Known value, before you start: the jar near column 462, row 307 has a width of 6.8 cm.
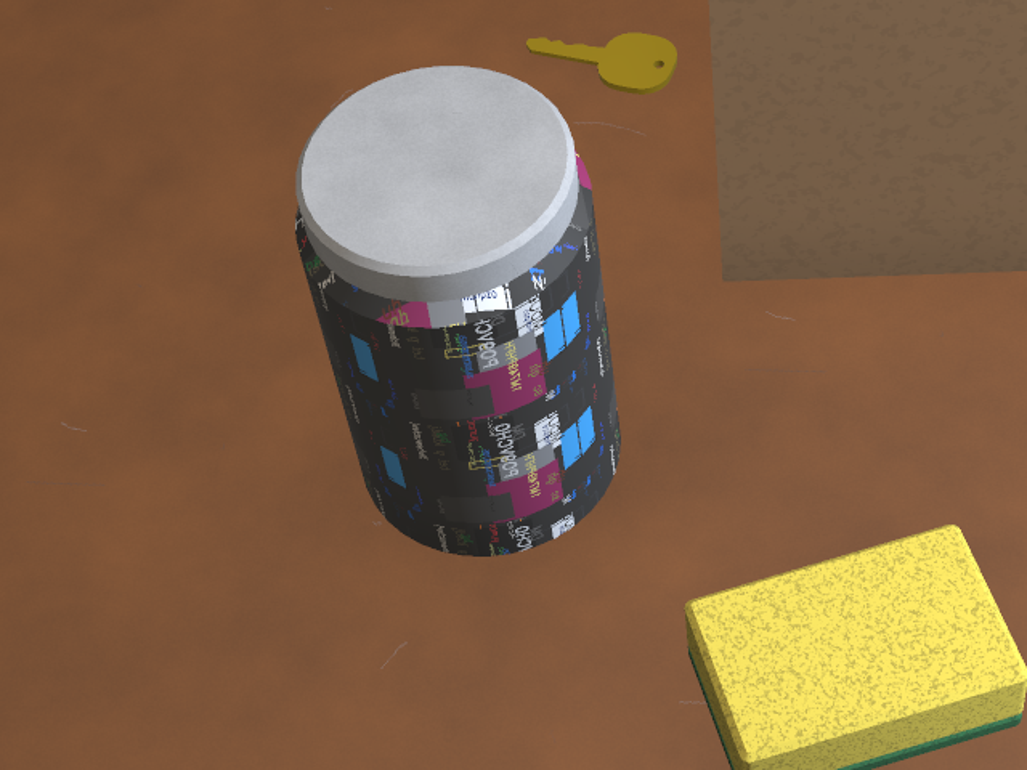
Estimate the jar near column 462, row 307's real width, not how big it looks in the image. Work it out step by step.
True size = 6.8 cm (as stated)
Answer: 6.8 cm
